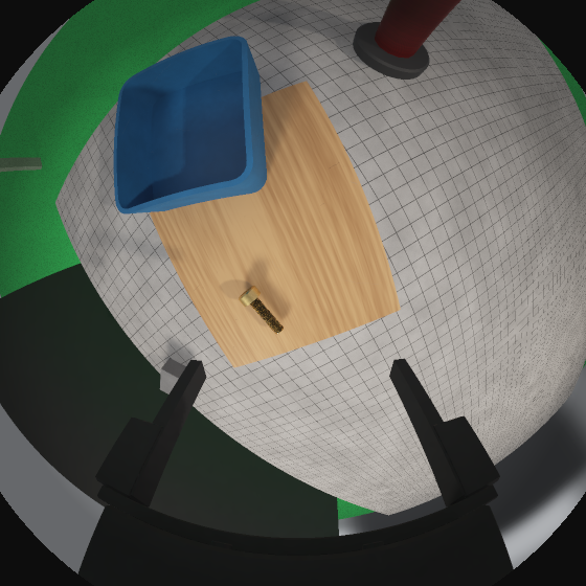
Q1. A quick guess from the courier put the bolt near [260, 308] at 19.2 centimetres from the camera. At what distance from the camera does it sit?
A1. It's 22.6 centimetres away.

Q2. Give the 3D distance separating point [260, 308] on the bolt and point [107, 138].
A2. Around 32.3 centimetres.

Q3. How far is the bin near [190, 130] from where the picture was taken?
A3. Approximately 17.4 centimetres.

